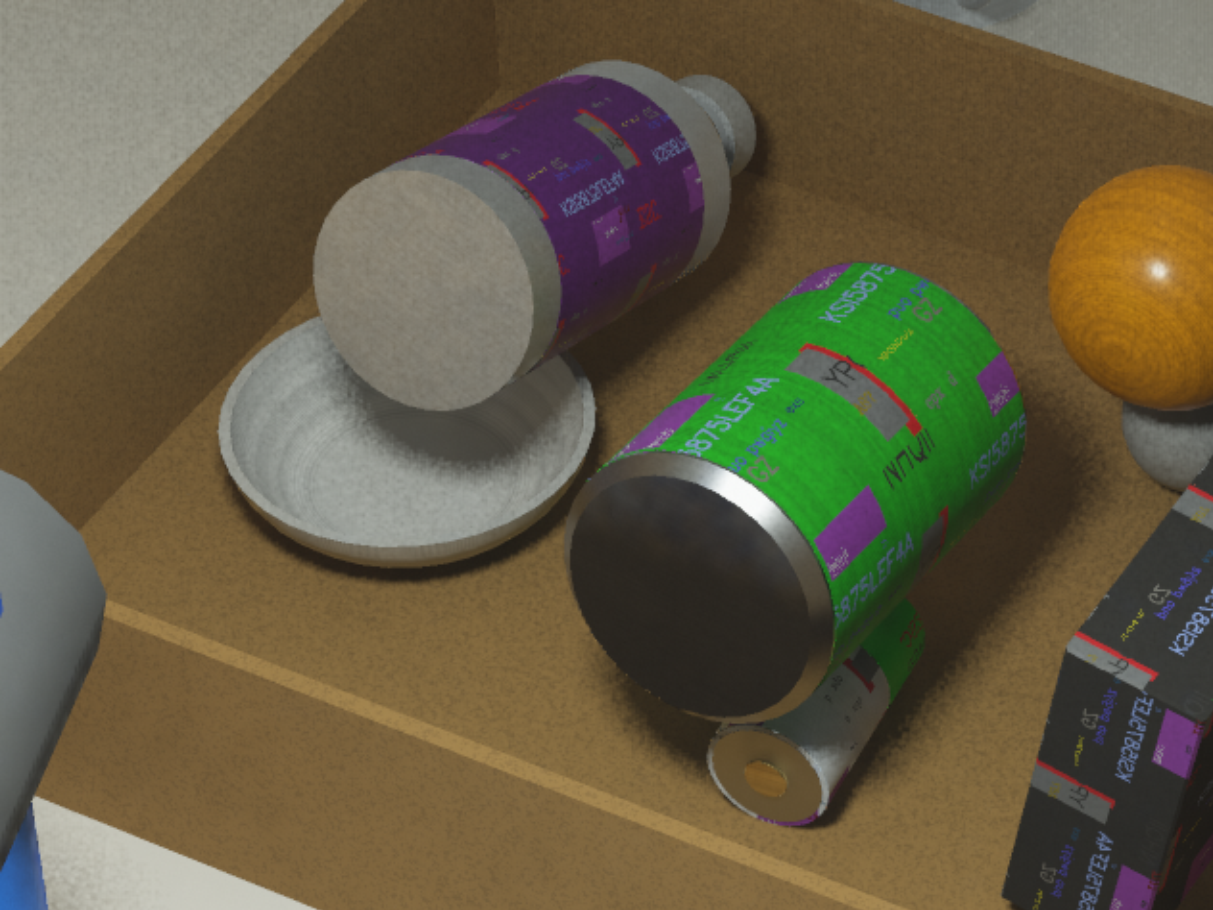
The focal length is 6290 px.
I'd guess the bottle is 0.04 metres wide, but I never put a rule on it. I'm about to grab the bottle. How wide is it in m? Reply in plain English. 0.06 metres wide.
